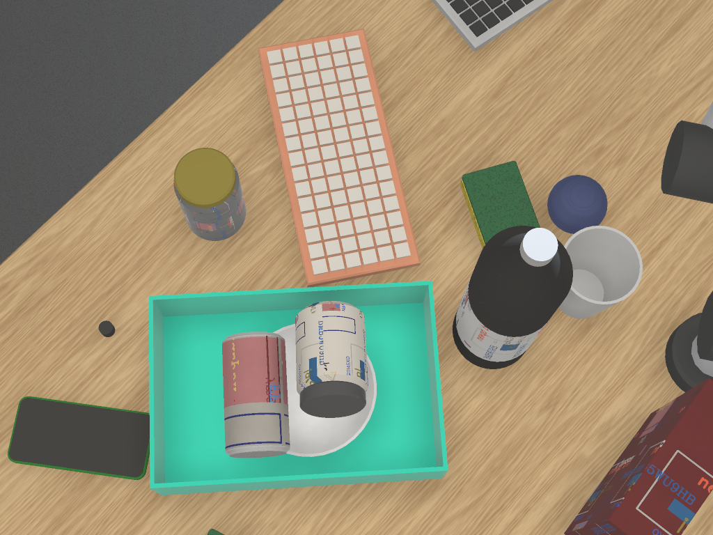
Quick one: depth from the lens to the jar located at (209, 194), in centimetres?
115.6 centimetres
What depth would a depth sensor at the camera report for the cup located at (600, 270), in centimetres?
124.3 centimetres
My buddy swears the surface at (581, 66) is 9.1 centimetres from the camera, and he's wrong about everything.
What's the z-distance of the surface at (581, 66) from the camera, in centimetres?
134 centimetres
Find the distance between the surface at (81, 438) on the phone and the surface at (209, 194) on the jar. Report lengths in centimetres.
29.9 centimetres
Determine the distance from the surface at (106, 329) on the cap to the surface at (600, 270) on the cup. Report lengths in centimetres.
55.2 centimetres
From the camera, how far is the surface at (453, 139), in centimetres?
130.9 centimetres
